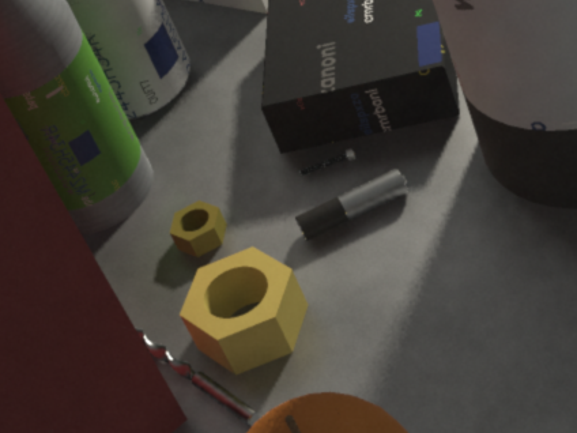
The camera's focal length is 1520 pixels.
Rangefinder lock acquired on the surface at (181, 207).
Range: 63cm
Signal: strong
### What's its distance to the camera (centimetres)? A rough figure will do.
63

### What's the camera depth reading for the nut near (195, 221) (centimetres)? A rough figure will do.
62

